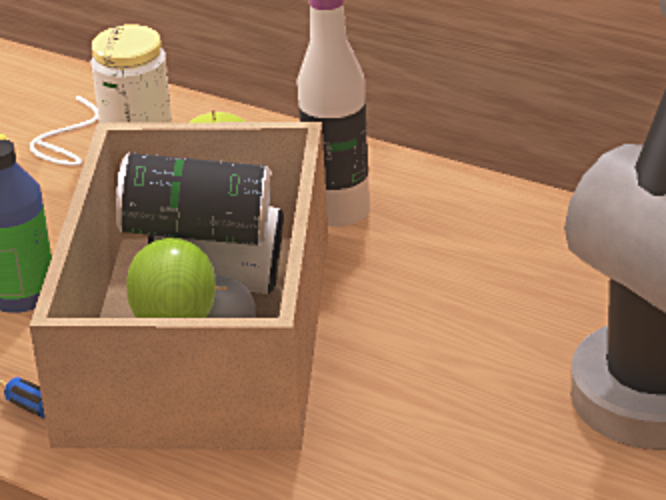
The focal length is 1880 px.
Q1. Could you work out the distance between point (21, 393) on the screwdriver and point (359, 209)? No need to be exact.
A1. Estimated: 0.4 meters.

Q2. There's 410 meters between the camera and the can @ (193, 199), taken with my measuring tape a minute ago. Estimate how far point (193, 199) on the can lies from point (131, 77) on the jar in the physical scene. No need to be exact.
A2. Around 0.3 meters.

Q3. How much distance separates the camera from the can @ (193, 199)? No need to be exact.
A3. Roughly 1.5 meters. The 410 meters figure must have the wrong number or unit.

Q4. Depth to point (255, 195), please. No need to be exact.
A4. Somewhere near 1.5 meters.

